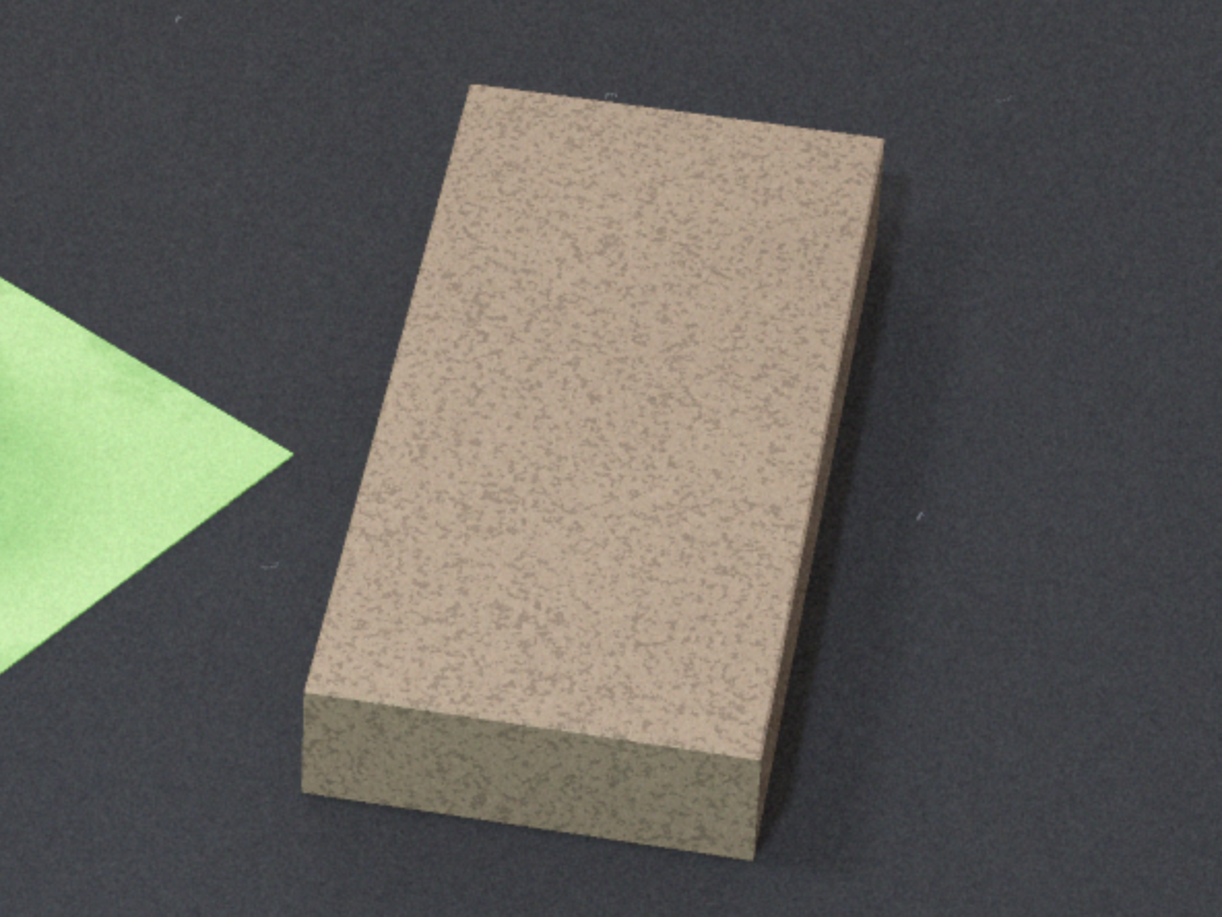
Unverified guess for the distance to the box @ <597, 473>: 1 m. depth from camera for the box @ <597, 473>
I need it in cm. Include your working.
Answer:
True size ≈ 11.1 cm
Edges: (378, 423), (819, 510)
Apparent size = √((819 − 378)² + (510 − 423)²) = 449 px
Focal length ≈ 7110 px
Depth = focal length × true size / apparent size = 7110 × 11.1 / 449 = 175.8 cm
